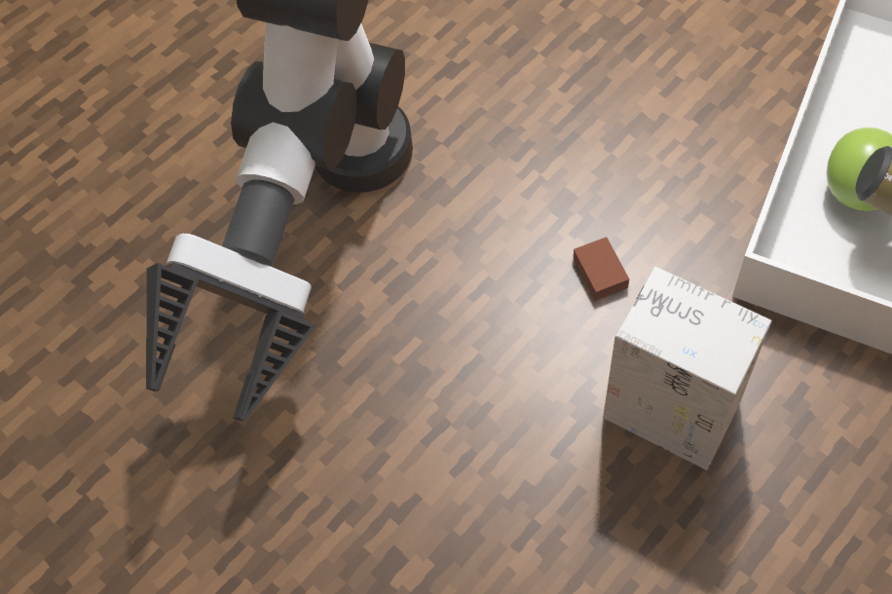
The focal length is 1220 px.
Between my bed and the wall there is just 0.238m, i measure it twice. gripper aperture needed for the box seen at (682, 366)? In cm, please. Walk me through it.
Distance from the camera ≈ 90.2 cm
Endpoints: (616, 336), (741, 396)
Size in pixels = √((741 - 616)² + (396 - 336)²) = 139 px
Physical size = distance from the camera · size in pixels / focal length = 90.2 · 139 / 1220 = 10.3 cm
